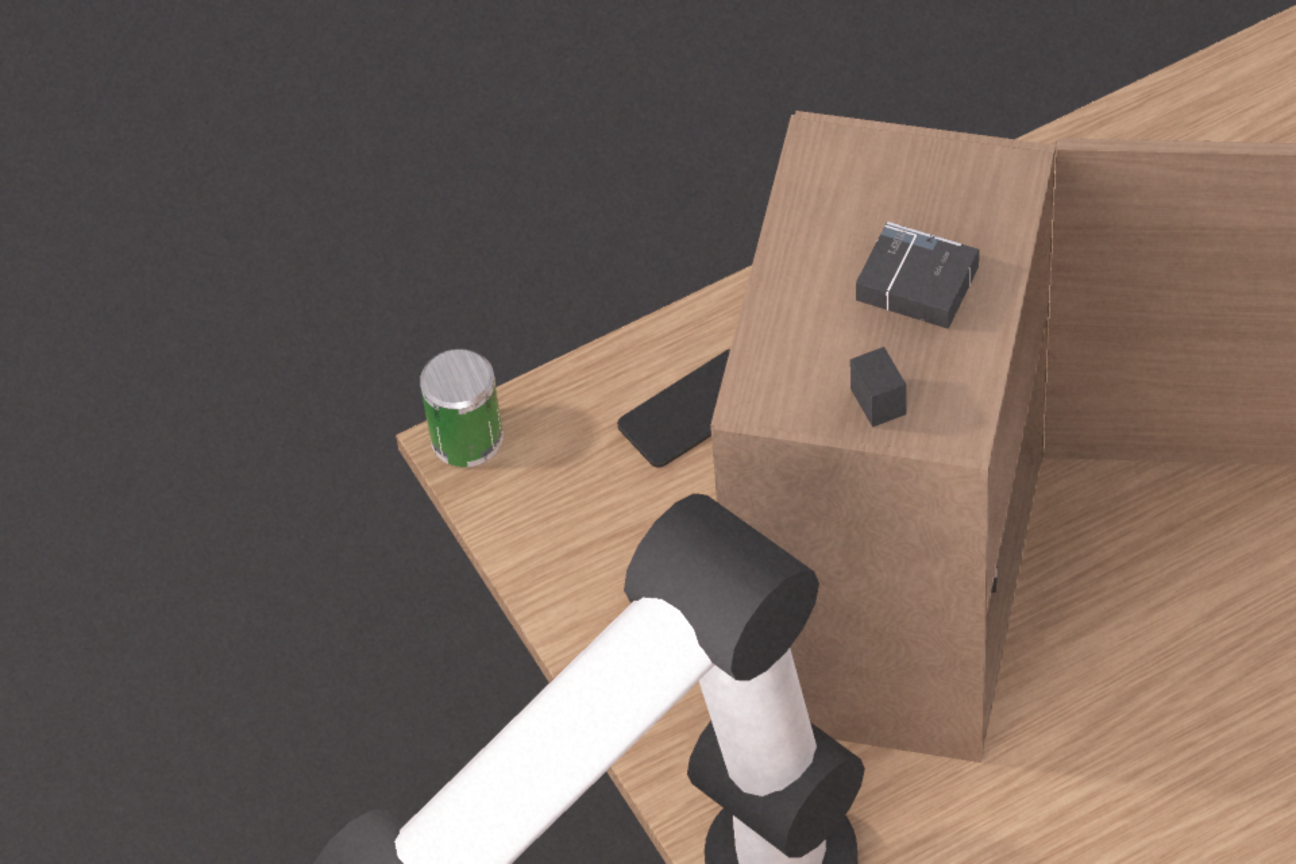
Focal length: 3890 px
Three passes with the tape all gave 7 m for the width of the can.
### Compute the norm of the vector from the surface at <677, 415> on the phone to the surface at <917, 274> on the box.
around 60cm

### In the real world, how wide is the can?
7 m can't be right. It looks like about 7cm.

